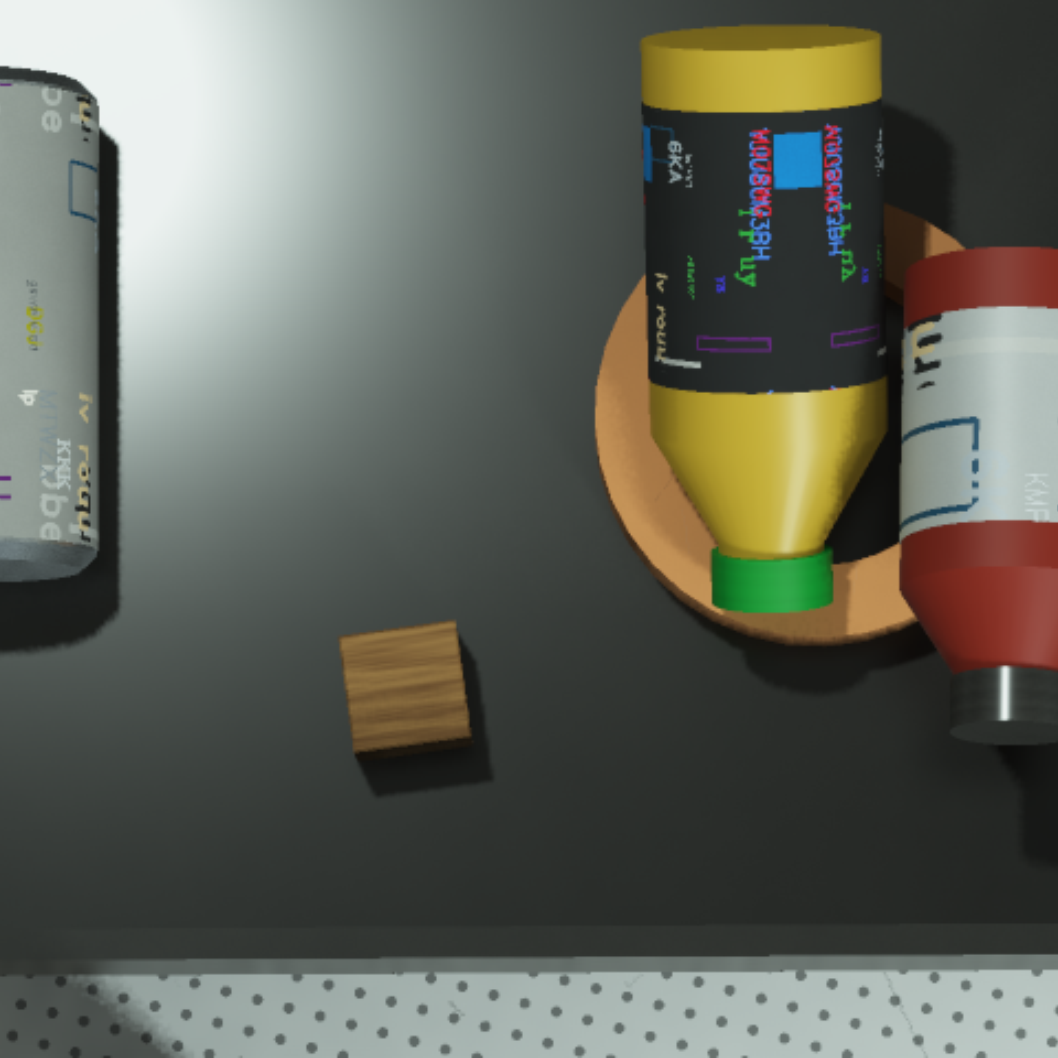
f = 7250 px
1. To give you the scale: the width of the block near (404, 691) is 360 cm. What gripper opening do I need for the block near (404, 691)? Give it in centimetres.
About 3 cm, going by the photo. Is 360 cm a typo?
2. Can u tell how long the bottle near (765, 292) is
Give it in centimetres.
14 cm
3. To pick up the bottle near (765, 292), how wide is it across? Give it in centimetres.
6 cm
